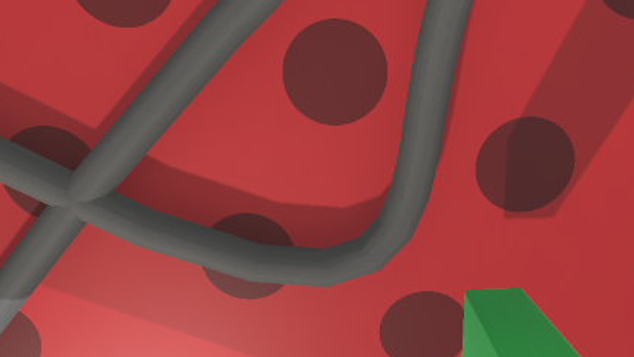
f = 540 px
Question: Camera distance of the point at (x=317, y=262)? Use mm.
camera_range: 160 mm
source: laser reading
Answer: 160 mm

